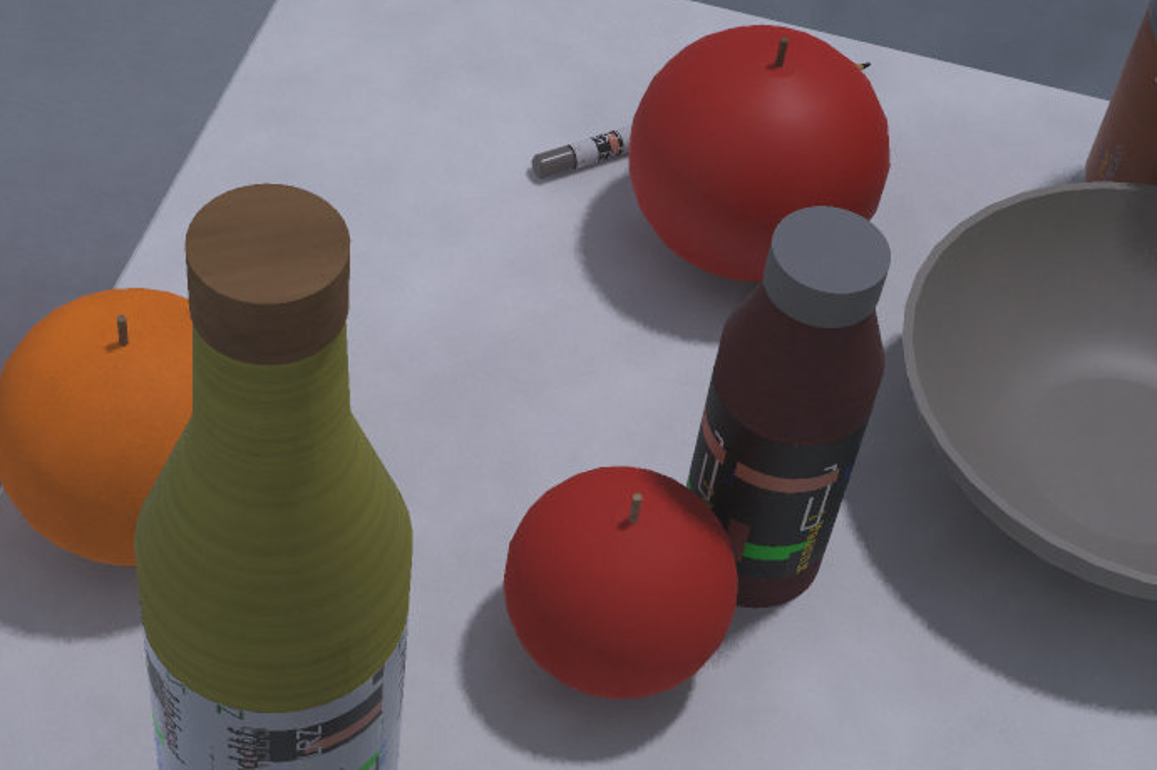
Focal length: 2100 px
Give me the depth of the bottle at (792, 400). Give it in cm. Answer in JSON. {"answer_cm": 54.3}
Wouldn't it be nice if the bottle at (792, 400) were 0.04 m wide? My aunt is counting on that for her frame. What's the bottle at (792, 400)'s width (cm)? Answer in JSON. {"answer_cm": 4.3}
